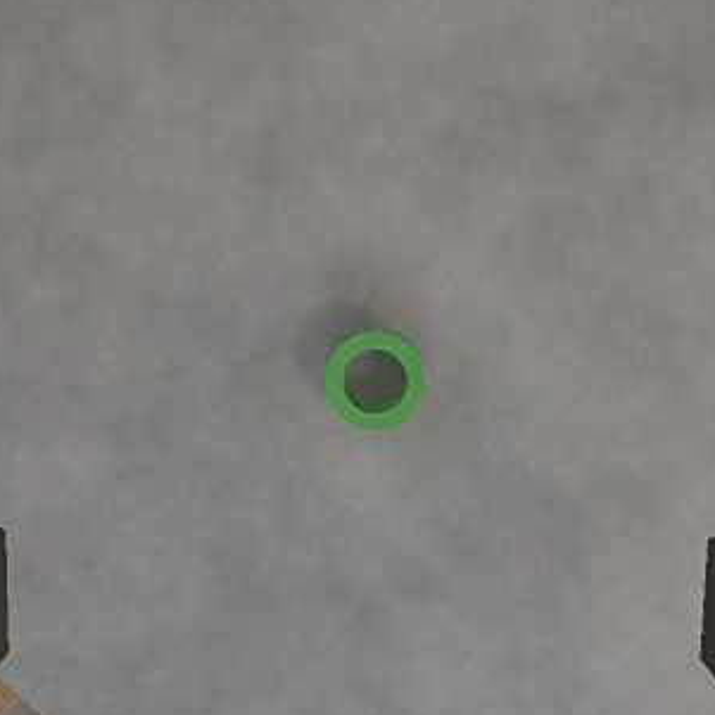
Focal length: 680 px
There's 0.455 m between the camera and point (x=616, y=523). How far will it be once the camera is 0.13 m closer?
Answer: Going by the figure you gave, it's 0.325 m.
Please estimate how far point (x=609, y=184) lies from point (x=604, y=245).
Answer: I get 0.04 m.
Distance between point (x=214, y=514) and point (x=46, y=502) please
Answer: 0.113 m
